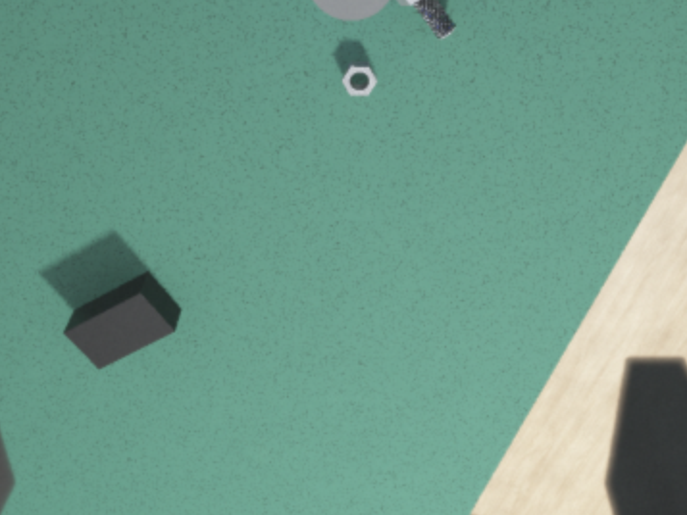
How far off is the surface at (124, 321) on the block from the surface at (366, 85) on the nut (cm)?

20.3 centimetres

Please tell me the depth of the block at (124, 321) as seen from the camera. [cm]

52.6 centimetres

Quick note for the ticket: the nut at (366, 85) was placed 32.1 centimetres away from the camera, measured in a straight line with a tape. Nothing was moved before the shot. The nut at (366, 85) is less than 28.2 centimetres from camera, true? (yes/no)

no

